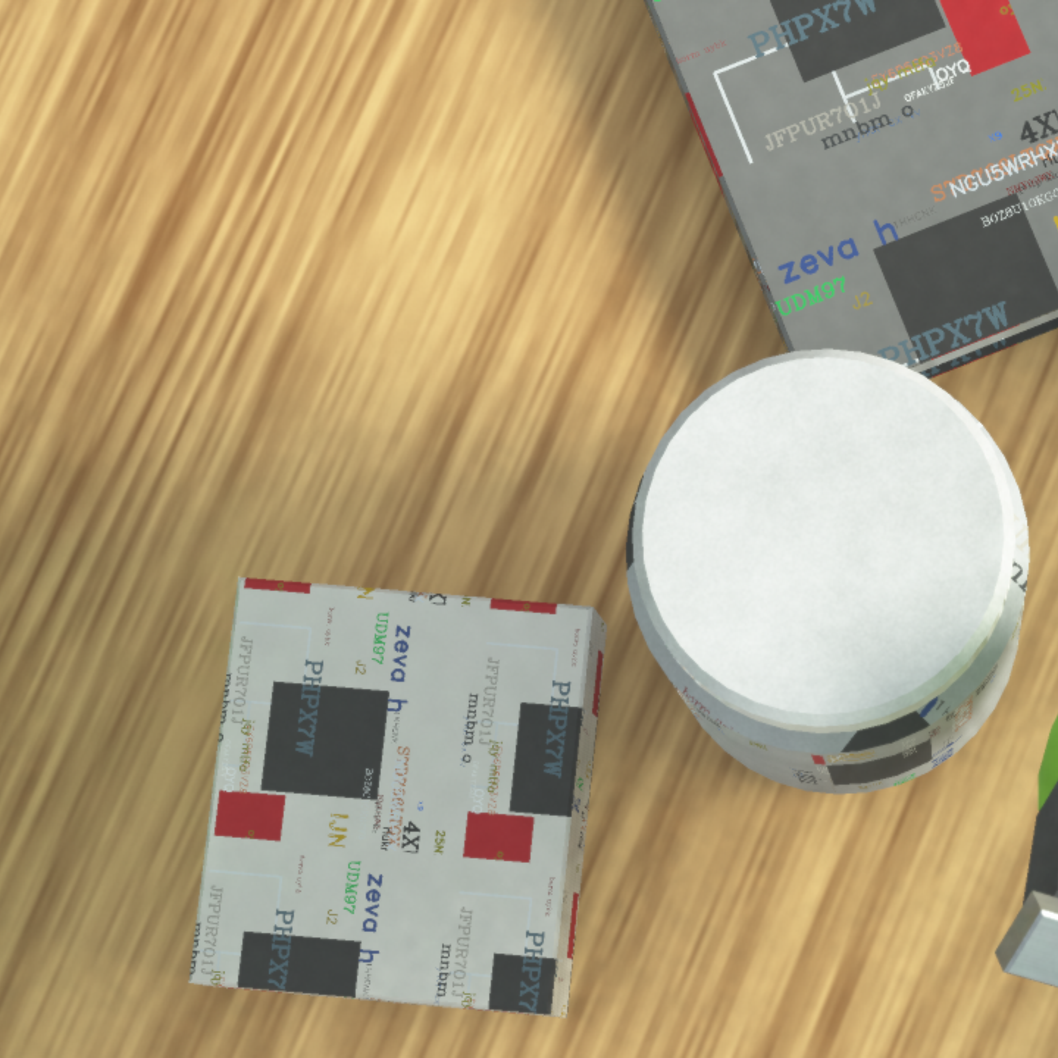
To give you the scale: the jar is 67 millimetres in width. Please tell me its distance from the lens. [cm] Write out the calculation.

True span = 6.7 cm (as stated)
Edge pixels: (669, 679), (1003, 457)
Span in the image = √((1003 − 669)² + (679 − 457)²) = 401 px
Focal length ≈ 3260 px
Distance from the camera = focal length × true span ÷ span in the image = 3260 × 6.7 ÷ 401 = 54.5 cm
